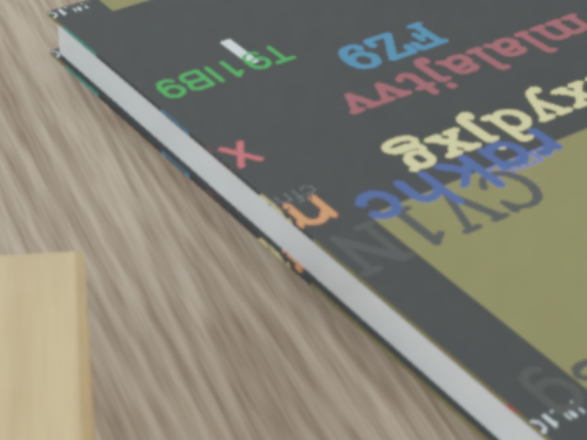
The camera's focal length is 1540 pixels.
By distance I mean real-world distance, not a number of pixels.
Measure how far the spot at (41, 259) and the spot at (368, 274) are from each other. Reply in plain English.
Estimated: 7.2 centimeters.
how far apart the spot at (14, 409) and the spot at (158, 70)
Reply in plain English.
Estimated: 14.3 centimeters.
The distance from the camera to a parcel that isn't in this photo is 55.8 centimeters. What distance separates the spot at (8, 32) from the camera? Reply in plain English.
The spot at (8, 32) sits about 35.1 centimeters away.
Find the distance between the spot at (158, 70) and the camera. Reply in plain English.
The depth is 31.7 centimeters.
